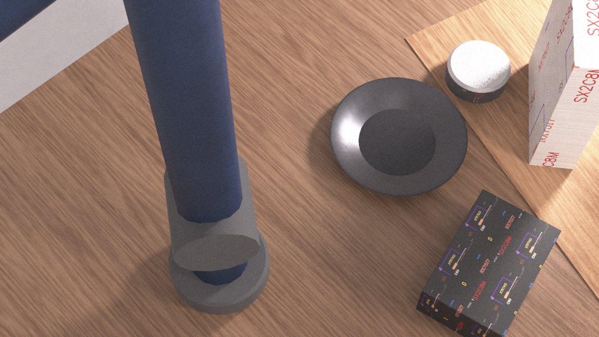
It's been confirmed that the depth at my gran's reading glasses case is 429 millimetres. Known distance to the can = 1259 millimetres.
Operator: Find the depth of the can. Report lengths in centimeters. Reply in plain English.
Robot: Seen from the camera, the can lies at a depth of 125.9 cm.
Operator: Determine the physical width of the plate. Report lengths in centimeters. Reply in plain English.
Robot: Width-wise, the plate comes in at 17.8 cm.
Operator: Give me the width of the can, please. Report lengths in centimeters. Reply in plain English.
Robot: Measured across, the can comes to 8.3 cm.
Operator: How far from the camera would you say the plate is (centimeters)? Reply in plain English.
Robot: The plate sits 124.9 cm from the camera.
